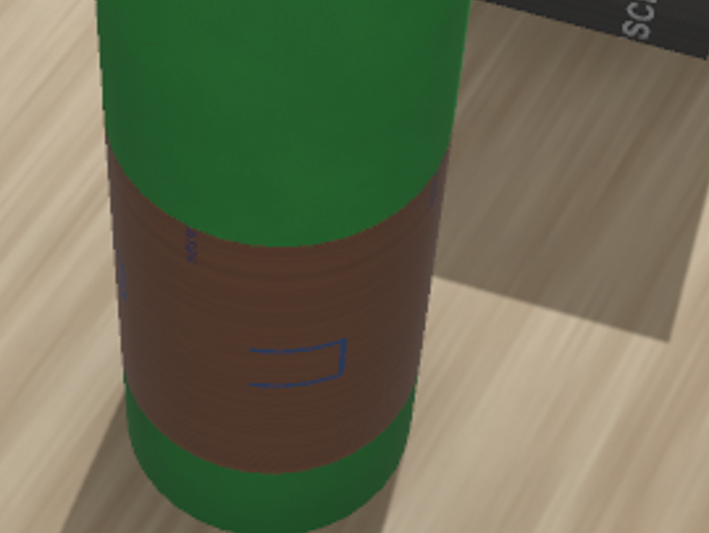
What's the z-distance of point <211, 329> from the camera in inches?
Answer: 21.6
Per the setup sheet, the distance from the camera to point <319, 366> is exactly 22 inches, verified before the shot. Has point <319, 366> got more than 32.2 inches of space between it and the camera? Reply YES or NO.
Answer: NO
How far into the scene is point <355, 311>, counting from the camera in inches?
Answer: 21.4
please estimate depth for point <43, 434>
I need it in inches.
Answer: 25.7
